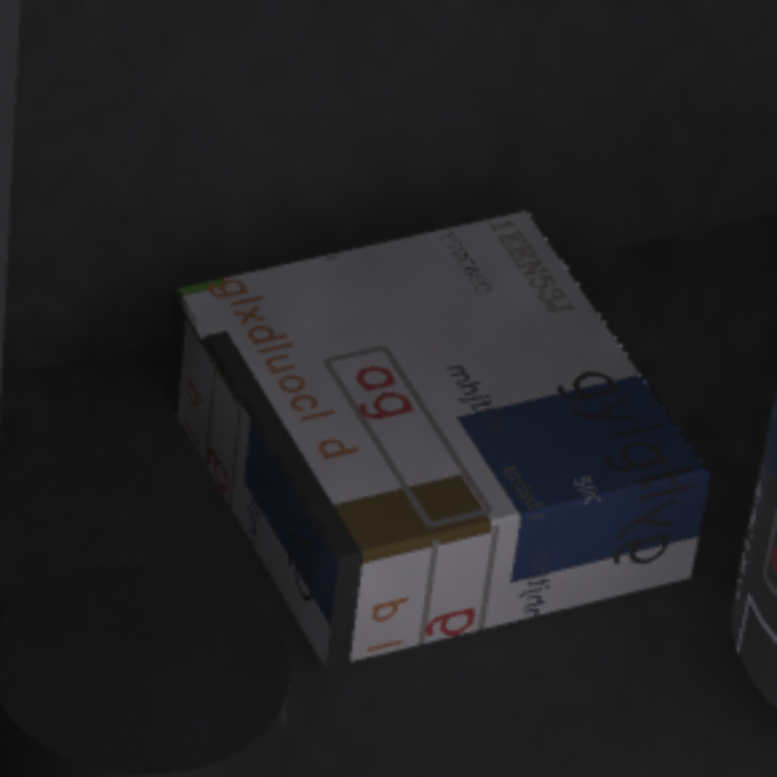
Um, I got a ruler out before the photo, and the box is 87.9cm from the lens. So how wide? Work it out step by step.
Distance from the camera ≈ 87.9 cm, as given
Edge pixels: (219, 486), (645, 381)
Apparent span = √((645 − 219)² + (486 − 381)²) = 439 px
Focal length ≈ 4810 px
True span = distance from the camera × apparent span / focal length = 87.9 × 439 / 4810 = 8.0 cm
